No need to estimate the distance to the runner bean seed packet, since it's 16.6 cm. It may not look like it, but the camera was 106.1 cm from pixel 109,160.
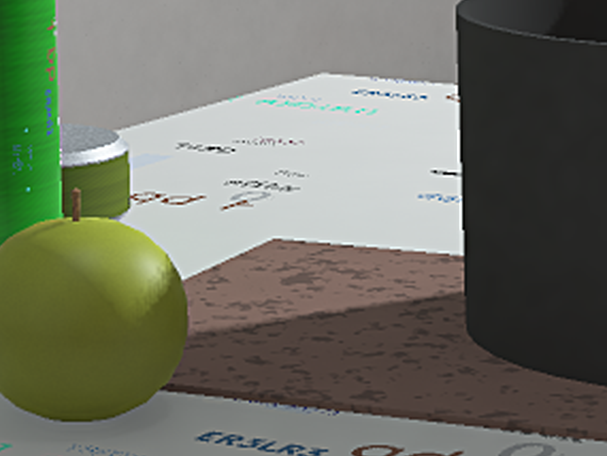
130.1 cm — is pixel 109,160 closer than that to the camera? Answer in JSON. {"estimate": true}
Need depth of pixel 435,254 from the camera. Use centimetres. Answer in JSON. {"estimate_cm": 100.7}
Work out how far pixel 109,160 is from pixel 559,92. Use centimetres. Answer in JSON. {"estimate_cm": 27.4}
